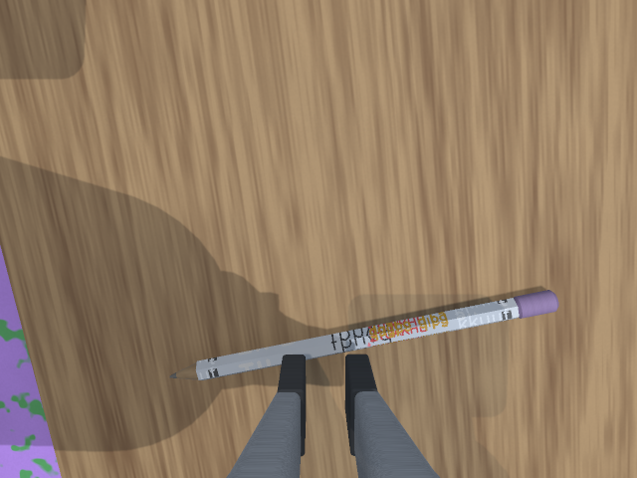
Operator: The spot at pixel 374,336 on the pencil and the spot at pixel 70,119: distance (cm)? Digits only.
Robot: 11.9
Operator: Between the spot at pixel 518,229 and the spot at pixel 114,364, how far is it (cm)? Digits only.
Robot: 14.5
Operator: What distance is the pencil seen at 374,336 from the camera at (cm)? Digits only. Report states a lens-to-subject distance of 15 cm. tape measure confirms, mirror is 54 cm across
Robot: 15
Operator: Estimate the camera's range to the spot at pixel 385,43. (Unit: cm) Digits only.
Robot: 13.9
